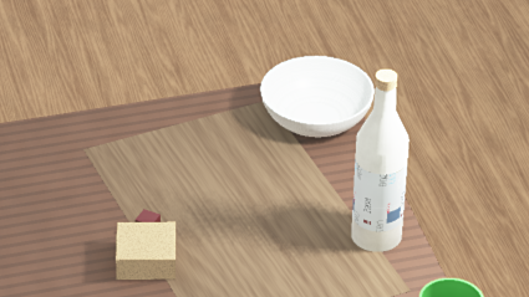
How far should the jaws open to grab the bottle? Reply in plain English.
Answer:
Just about 0.07 metres.
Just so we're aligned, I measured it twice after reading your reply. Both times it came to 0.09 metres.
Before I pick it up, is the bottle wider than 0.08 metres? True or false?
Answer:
True.
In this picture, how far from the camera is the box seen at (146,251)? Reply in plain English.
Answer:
3.9 metres.
